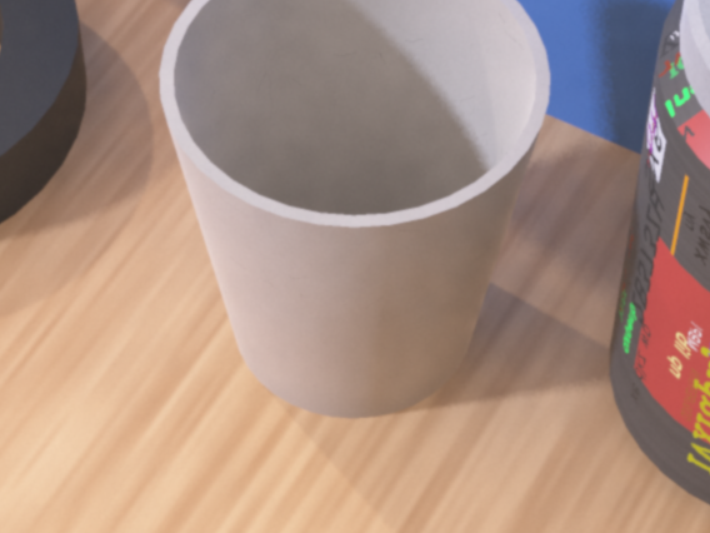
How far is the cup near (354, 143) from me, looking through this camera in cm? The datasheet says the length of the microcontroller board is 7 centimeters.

55 cm.

